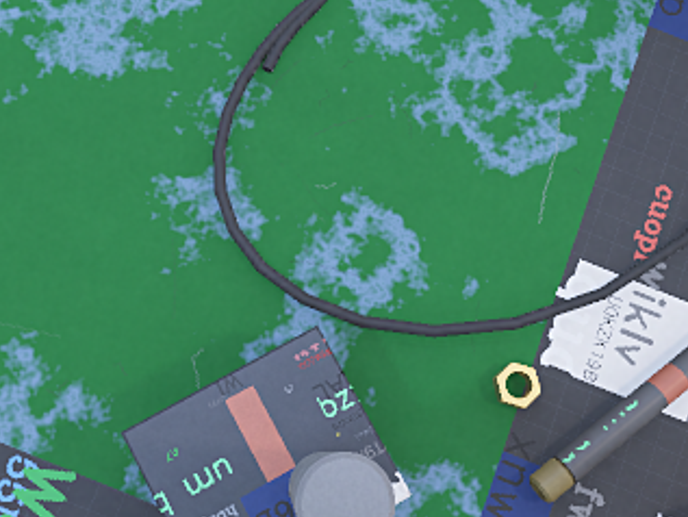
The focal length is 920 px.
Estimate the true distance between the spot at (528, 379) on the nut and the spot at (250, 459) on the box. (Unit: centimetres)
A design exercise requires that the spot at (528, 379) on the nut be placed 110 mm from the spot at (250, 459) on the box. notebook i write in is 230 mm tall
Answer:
9.7
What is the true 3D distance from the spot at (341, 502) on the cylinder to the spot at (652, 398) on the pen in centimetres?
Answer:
15.6
